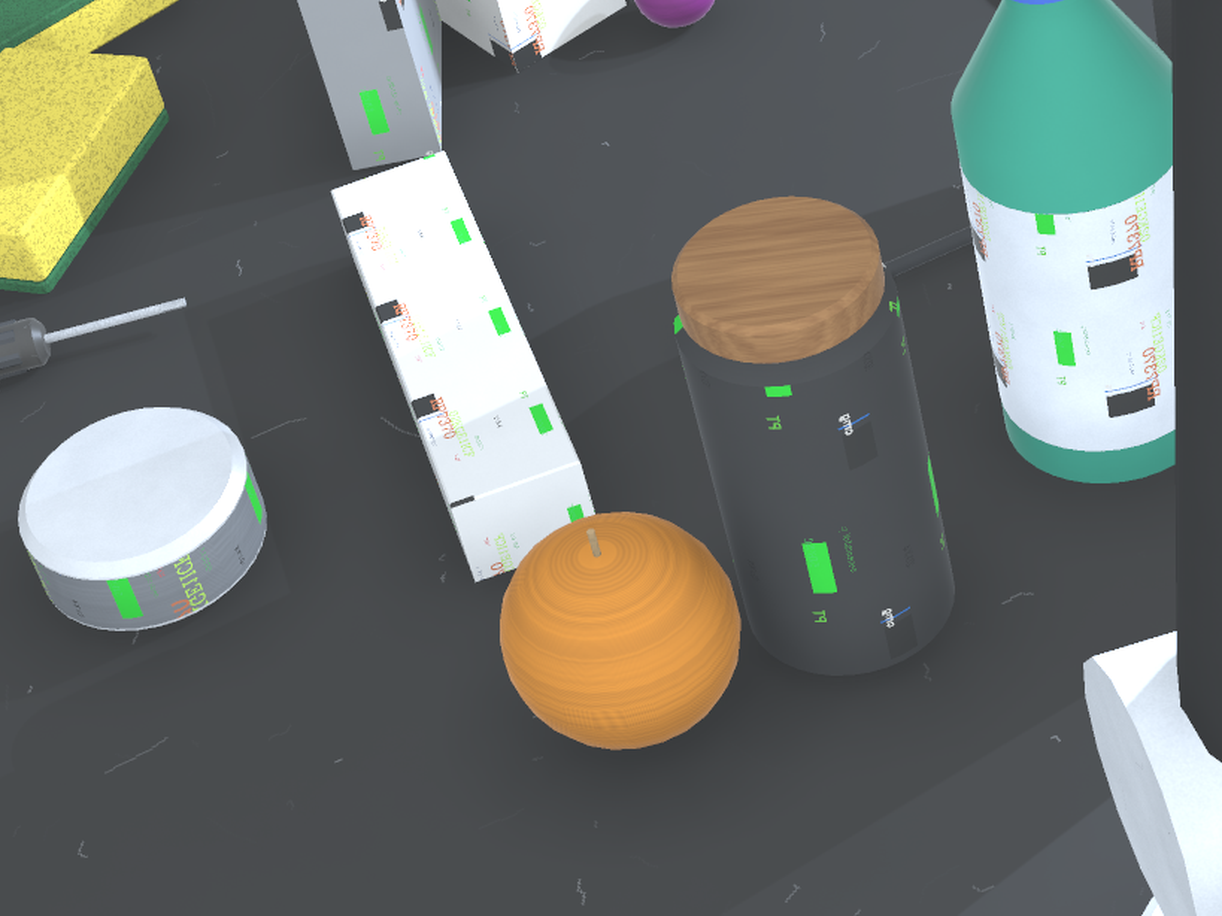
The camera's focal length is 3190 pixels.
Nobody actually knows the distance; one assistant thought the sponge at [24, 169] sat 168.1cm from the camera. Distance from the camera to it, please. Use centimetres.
Approximately 129.3cm

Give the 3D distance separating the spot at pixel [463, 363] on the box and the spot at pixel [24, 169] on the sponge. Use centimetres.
Approximately 24.9cm

